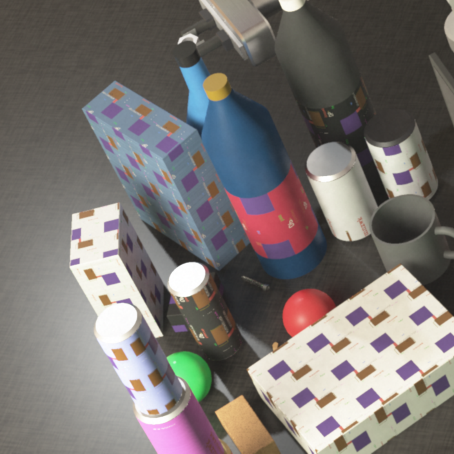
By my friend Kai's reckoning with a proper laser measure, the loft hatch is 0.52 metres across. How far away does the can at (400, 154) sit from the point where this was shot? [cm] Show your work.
True span ≈ 11.4 cm
Edges: (383, 110), (414, 194)
Span in the image = √((414 − 383)² + (194 − 110)²) = 90 px
Focal length ≈ 2110 px
Distance from the camera = focal length × true span ÷ span in the image = 2110 × 11.4 ÷ 90 = 267.3 cm
